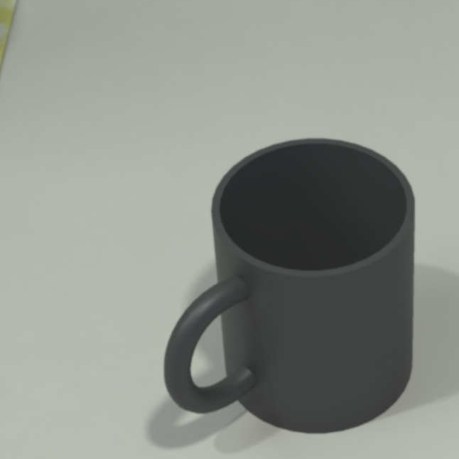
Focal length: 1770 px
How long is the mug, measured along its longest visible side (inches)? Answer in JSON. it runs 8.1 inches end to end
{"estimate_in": 8.1}
